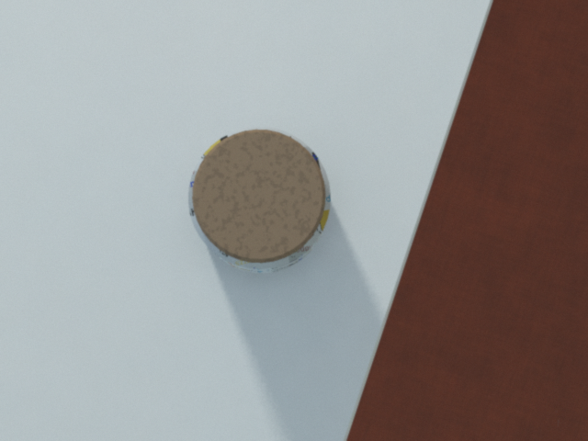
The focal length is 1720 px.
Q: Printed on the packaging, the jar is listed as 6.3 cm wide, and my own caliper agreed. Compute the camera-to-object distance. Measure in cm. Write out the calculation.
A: Actual size ≈ 6.3 cm, as given
Edge pixels: (209, 147), (310, 249)
Size in the image = √((310 − 209)² + (249 − 147)²) = 144 px
Distance from the camera = focal length × actual size ÷ size in the image = 1720 × 6.3 ÷ 144 = 75.2 cm
